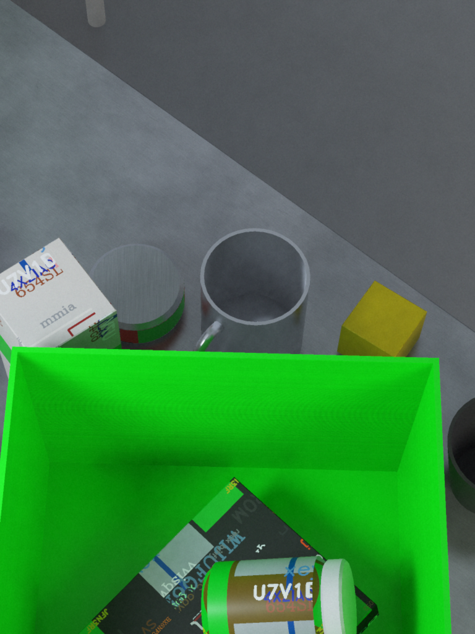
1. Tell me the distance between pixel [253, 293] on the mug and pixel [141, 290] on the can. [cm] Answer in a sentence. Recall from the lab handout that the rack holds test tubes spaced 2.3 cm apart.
As the crow flies, pixel [253, 293] on the mug to pixel [141, 290] on the can is 10.3 cm.
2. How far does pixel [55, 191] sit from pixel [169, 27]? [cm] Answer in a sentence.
A straight line from pixel [169, 27] to pixel [55, 191] would be 97.9 cm long.
